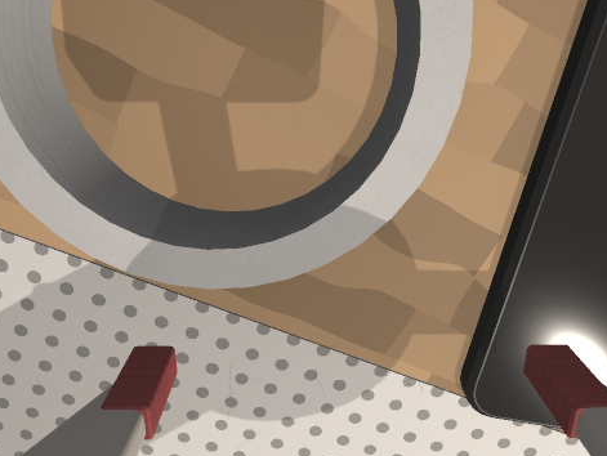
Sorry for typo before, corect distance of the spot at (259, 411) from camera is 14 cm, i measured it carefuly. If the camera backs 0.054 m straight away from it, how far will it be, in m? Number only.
0.194

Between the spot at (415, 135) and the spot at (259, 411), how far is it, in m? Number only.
0.093

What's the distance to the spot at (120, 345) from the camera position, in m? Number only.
0.133

